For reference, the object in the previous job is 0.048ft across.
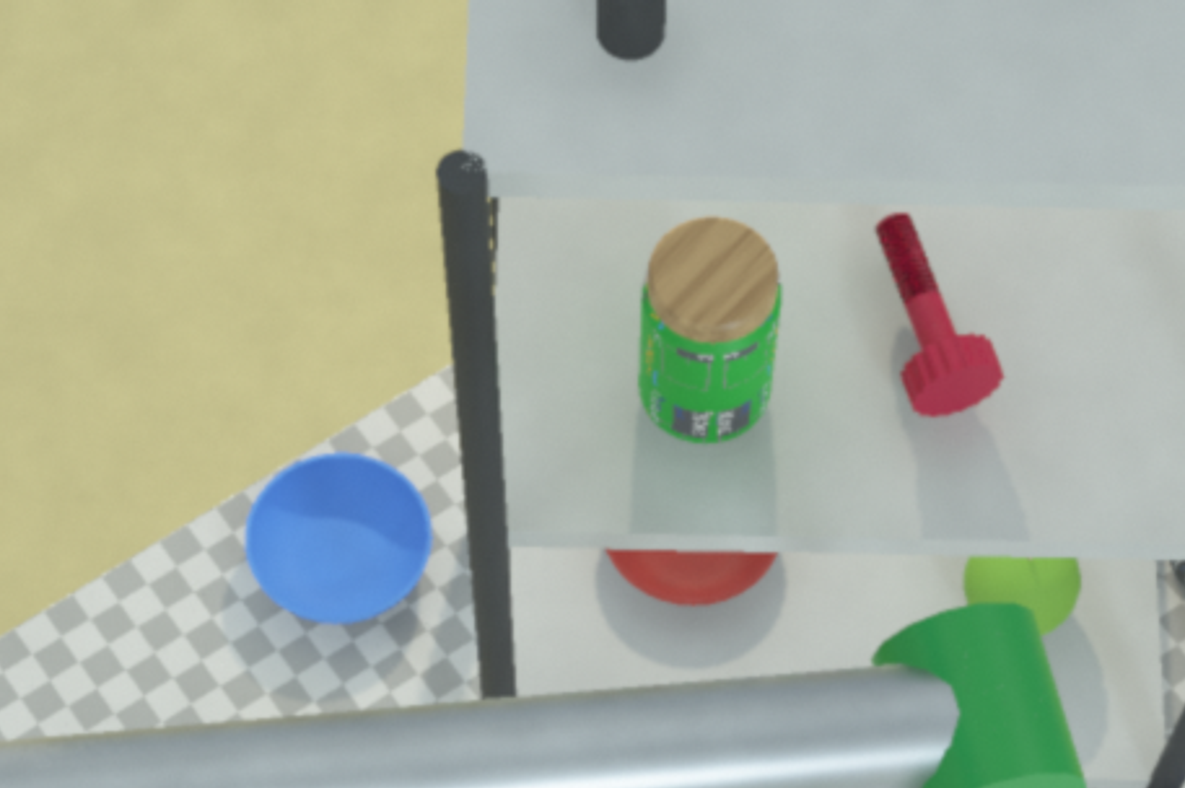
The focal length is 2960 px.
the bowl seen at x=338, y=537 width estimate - 0.4ft.
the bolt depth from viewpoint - 4.7ft.
